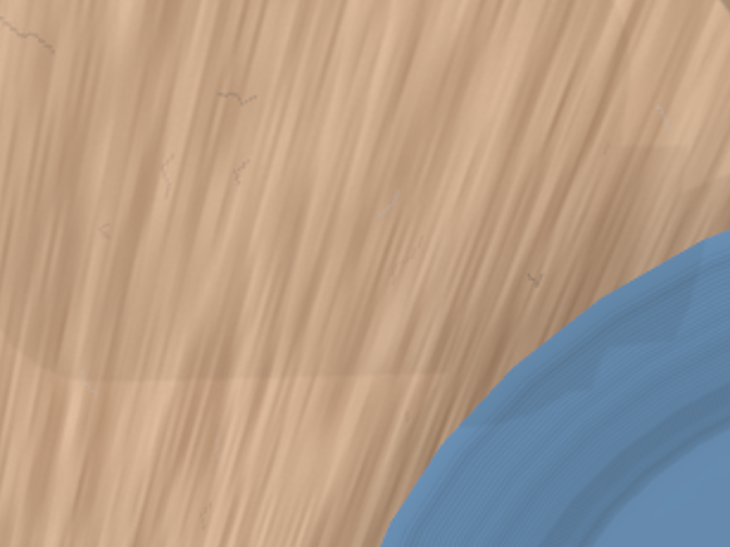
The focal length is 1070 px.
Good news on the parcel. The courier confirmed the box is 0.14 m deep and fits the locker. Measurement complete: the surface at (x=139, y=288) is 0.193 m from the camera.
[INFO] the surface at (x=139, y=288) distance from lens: 0.193 m
